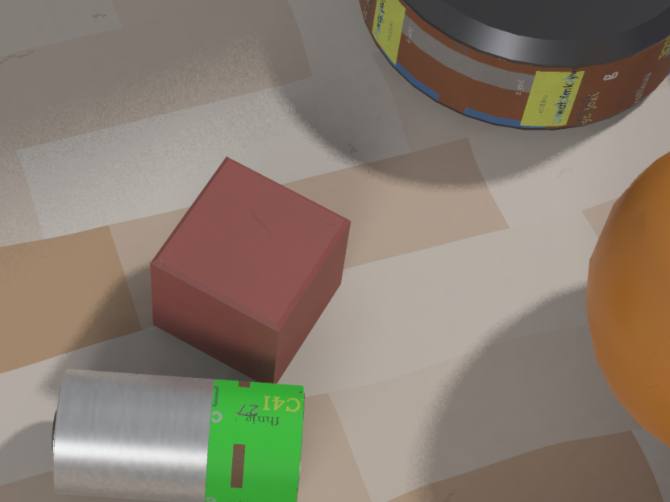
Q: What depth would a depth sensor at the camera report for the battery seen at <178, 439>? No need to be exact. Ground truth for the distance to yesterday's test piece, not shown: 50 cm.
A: Approximately 34 cm.
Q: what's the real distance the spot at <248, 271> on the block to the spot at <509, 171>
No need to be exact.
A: Approximately 8 cm.
